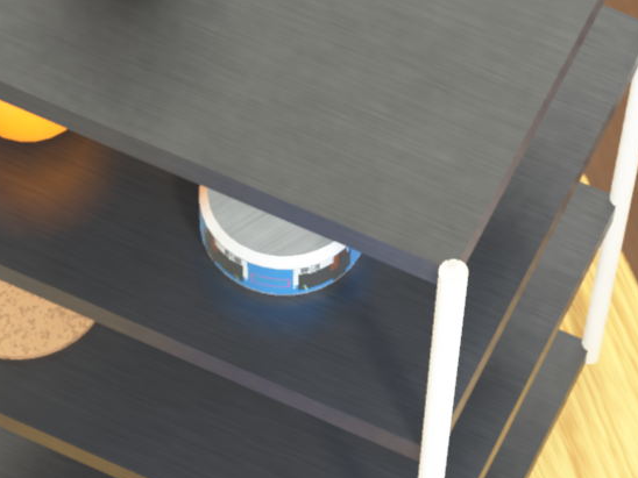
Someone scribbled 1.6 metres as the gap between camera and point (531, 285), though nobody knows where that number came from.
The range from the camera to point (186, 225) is 1.53 metres.
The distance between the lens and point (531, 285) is 1.72 metres.
